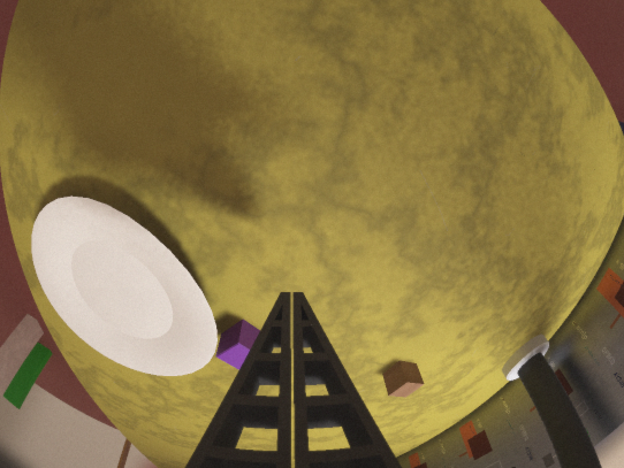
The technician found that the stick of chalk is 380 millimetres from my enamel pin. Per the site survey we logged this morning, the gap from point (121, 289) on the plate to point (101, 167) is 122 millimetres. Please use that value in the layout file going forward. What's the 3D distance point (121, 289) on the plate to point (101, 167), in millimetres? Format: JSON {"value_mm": 122}
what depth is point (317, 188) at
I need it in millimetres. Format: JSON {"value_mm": 174}
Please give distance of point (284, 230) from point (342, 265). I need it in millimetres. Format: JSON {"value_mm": 56}
